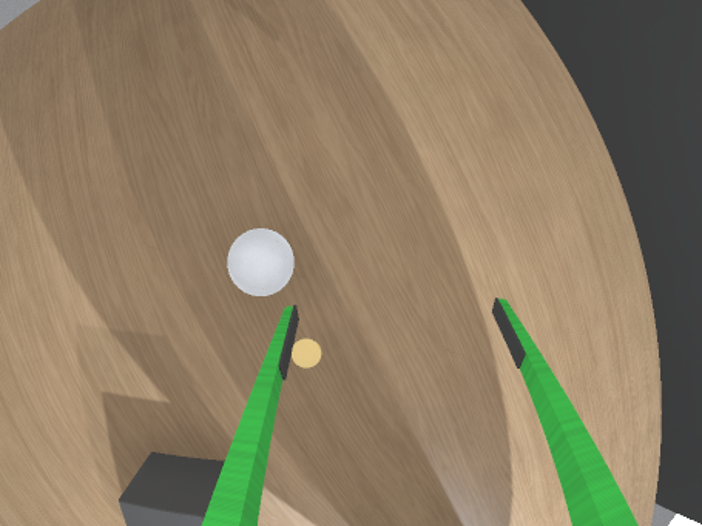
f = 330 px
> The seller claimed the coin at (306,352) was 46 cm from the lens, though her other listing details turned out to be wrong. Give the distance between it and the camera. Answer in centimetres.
22.1 centimetres
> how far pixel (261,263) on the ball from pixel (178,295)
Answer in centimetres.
7.8 centimetres
